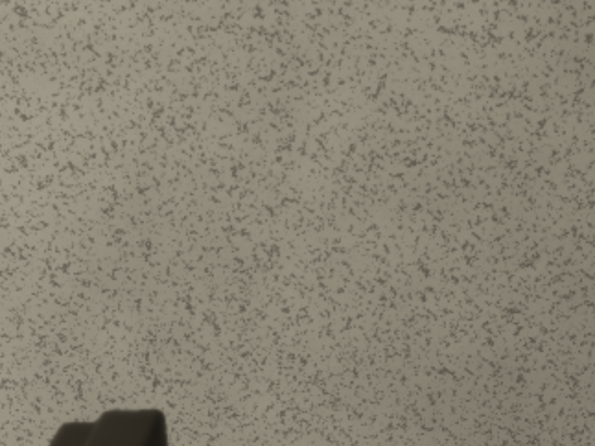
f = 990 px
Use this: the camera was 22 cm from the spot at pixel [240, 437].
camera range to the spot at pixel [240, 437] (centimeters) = 22
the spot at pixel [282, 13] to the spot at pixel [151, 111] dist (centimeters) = 3.2
